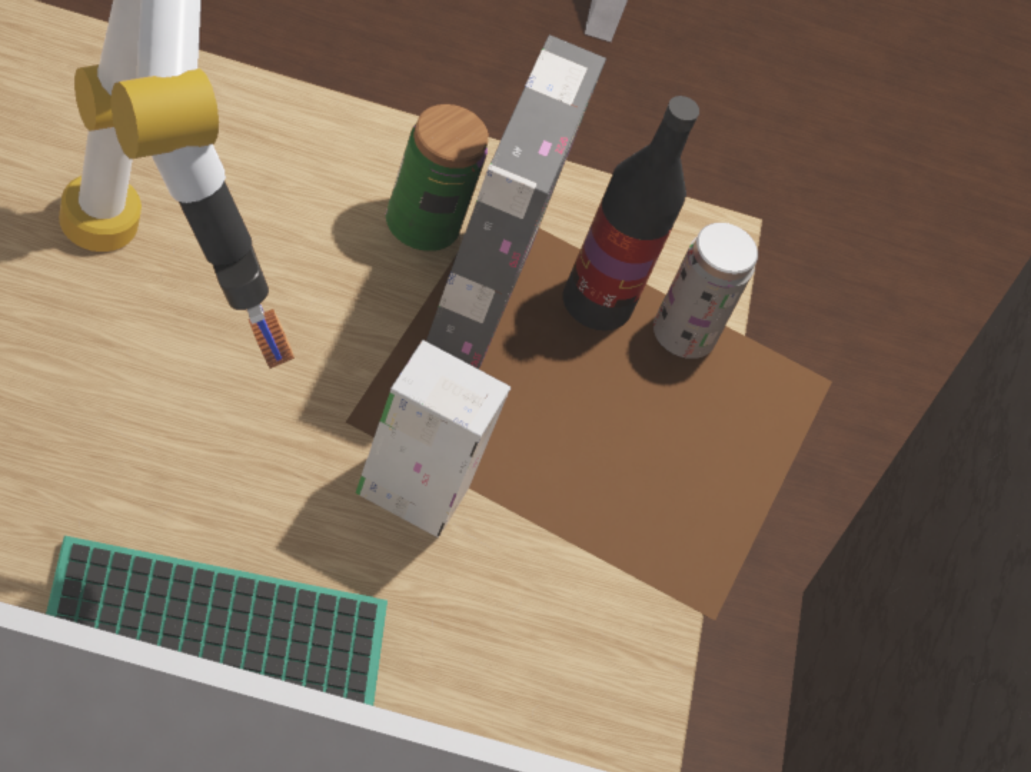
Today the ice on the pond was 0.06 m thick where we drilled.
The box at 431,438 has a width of 0.1 m.
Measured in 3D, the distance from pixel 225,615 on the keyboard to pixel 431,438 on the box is 0.24 m.
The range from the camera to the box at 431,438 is 2.11 m.
